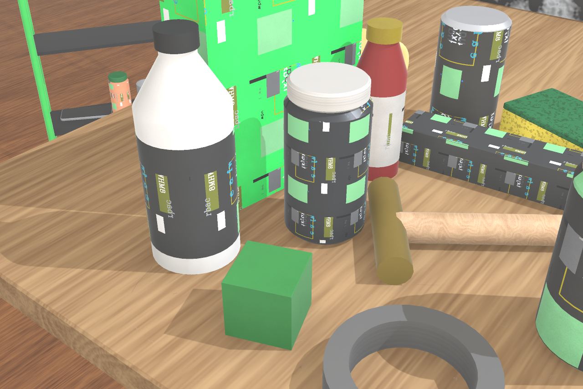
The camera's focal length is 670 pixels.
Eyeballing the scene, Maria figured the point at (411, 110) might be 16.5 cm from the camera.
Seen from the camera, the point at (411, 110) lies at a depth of 74.4 cm.
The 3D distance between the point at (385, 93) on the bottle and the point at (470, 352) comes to 24.5 cm.
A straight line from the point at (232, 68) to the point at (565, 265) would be 27.1 cm long.
